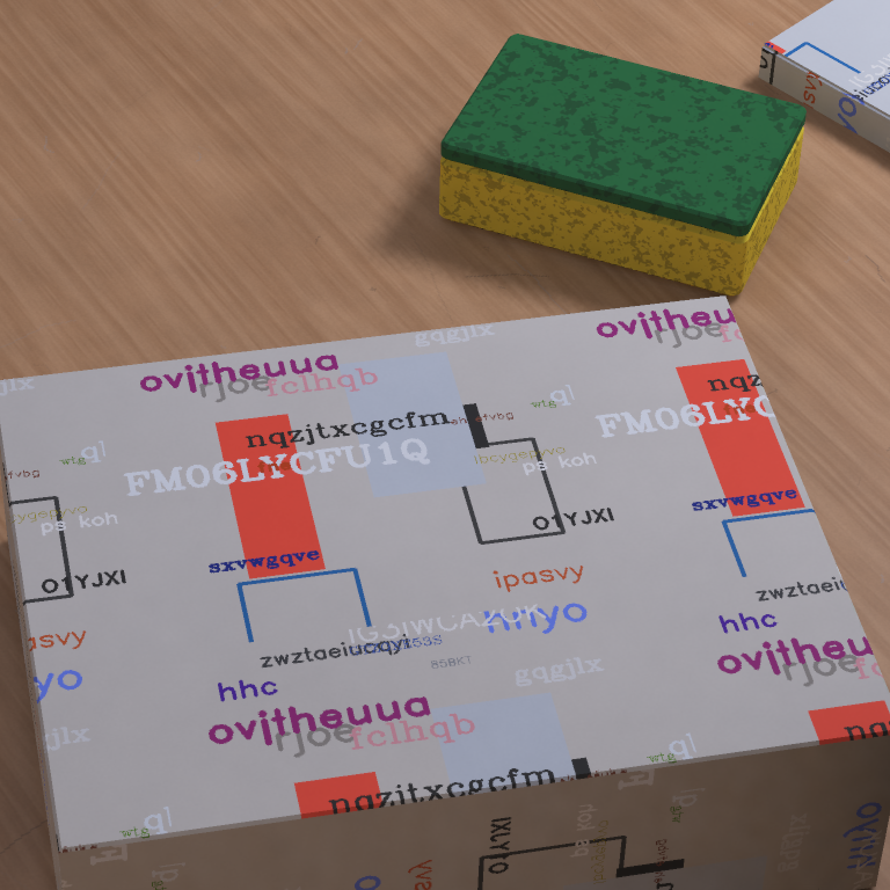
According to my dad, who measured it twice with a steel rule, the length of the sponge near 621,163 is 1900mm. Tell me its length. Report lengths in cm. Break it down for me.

1900mm can't be right, so I'll go by the picture.
Depth ≈ 95.8 cm
Opposite edges: (456, 117), (783, 205)
Size in pixels = √((783 − 456)² + (205 − 117)²) = 339 px
Focal length ≈ 3040 px
True size = depth × size in pixels / focal length = 95.8 × 339 / 3040 = 10.7 cm
